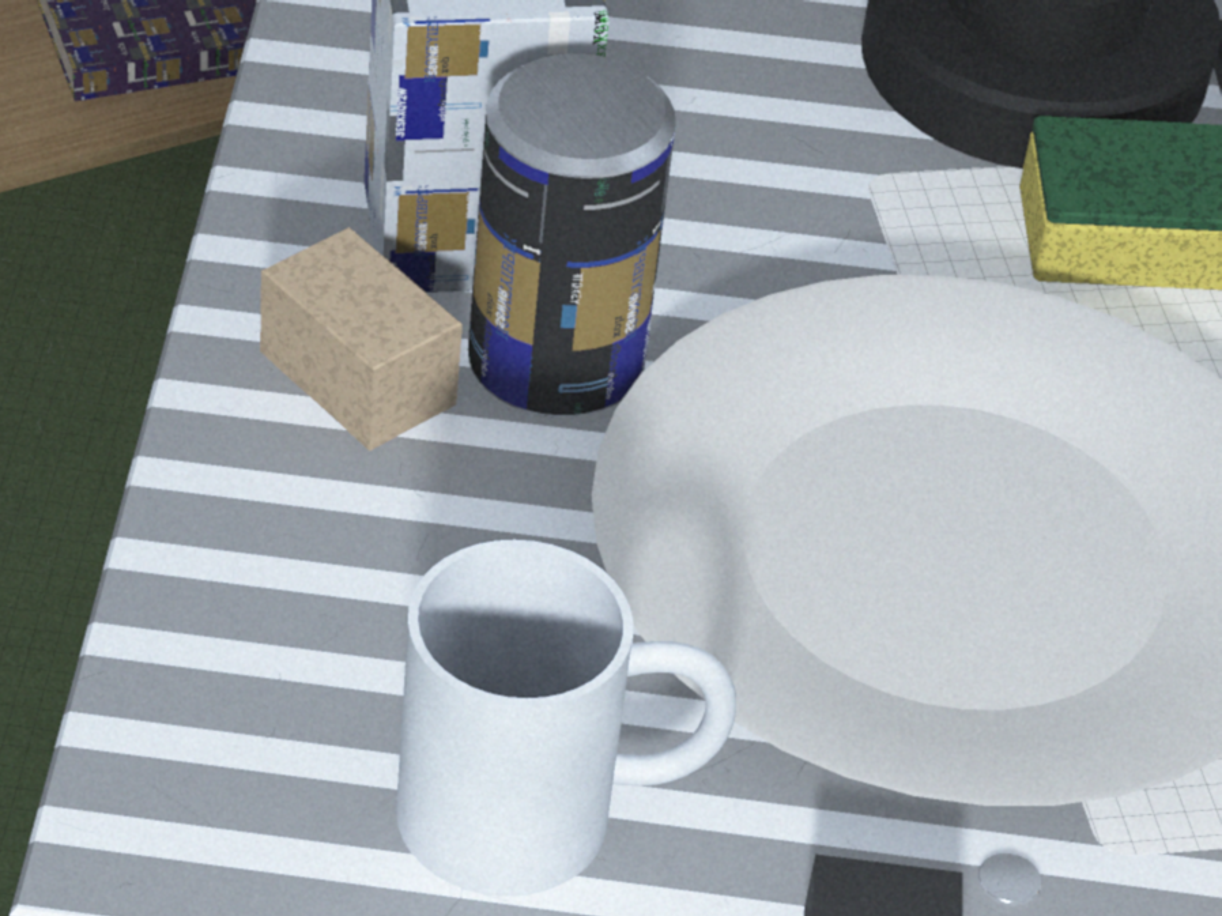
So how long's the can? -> 133mm
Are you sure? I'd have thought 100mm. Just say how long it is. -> 133mm
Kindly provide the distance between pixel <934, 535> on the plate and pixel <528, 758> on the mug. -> 233mm
